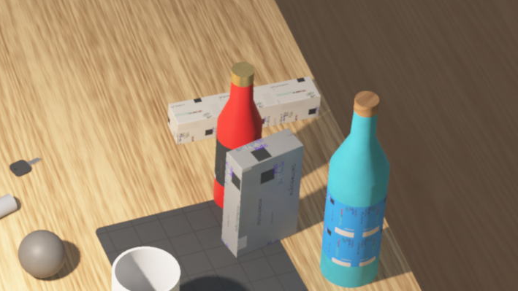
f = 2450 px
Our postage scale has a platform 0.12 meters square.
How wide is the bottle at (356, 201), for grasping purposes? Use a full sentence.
The span of the bottle at (356, 201) from edge to edge is 0.08 meters.
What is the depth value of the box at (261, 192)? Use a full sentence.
Measured from the camera, the box at (261, 192) is 3.18 meters away.
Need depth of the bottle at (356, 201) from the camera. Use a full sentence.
The bottle at (356, 201) sits 3.09 meters from the camera.
